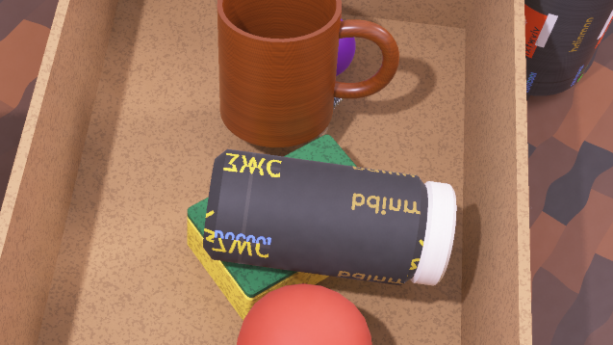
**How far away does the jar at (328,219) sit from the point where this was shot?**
51.9 centimetres.

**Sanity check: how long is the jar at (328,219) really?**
12.9 centimetres.

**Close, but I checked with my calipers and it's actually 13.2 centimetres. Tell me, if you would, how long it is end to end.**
13.2 centimetres.

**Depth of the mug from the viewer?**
57.8 centimetres.

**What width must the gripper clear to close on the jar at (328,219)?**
6.1 centimetres.

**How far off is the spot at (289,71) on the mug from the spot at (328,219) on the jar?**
10.3 centimetres.

